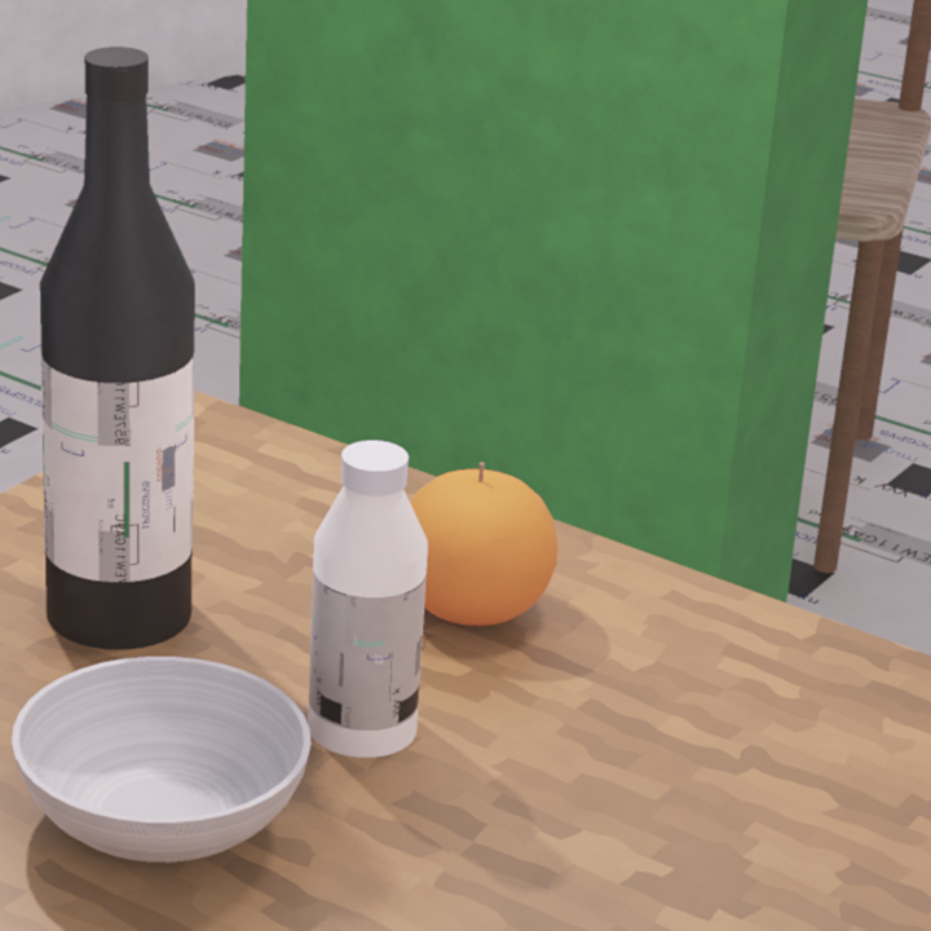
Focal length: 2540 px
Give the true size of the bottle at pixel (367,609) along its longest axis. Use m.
About 0.154 metres.
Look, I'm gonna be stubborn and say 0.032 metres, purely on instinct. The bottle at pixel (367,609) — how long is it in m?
About 0.154 metres.
